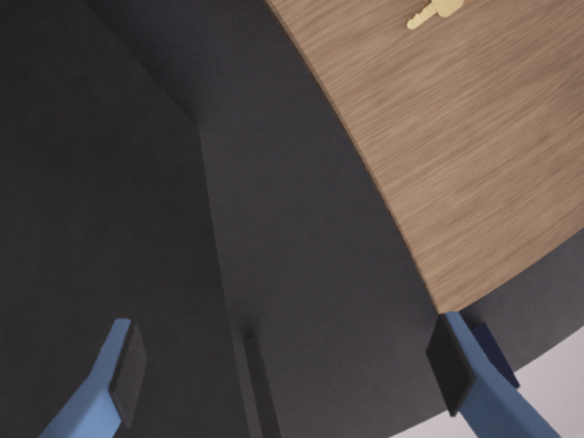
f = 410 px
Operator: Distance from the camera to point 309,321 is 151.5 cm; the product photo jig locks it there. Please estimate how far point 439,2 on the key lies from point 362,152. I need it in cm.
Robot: 8.7
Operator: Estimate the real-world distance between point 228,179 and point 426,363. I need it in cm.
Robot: 175.4
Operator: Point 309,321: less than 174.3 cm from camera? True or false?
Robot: true
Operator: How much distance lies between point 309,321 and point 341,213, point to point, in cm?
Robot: 53.6
